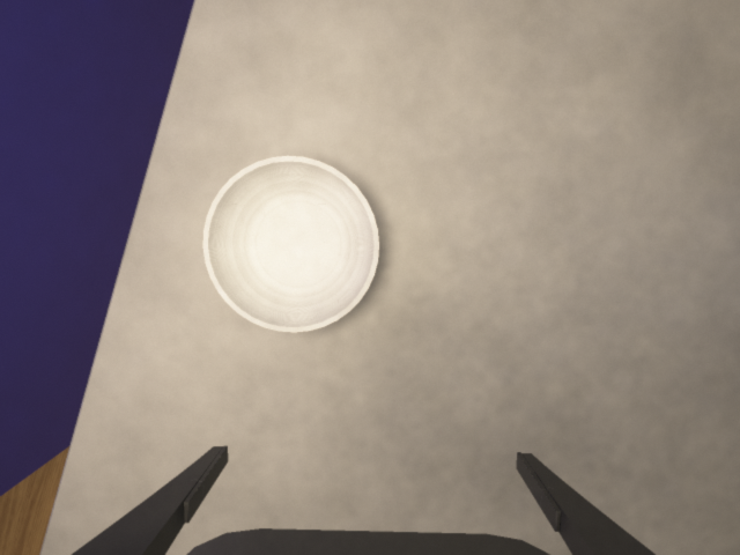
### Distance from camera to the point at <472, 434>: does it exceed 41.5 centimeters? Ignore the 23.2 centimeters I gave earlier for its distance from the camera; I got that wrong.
no

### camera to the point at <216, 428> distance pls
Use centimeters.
It's about 28.4 centimeters away.

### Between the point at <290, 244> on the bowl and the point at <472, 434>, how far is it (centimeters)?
Approximately 18.1 centimeters.

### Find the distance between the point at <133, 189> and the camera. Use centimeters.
The camera is 67.6 centimeters from the point at <133, 189>.

